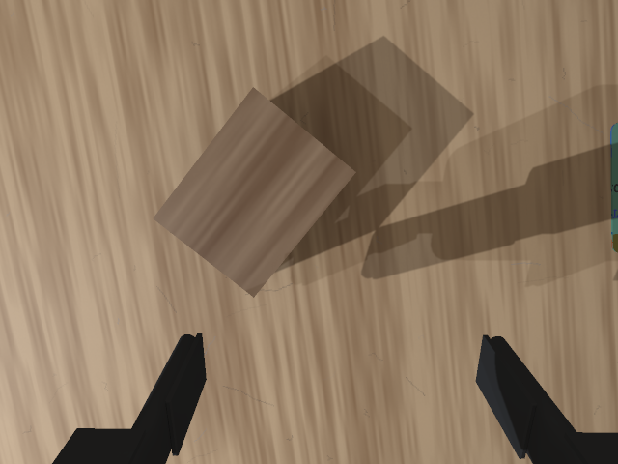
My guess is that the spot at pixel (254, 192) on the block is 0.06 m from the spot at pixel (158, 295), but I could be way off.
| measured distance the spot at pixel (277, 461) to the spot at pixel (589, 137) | 0.19 m |
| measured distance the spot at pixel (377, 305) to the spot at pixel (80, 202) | 0.13 m |
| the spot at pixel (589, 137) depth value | 0.17 m |
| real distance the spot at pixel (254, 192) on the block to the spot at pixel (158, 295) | 0.07 m |
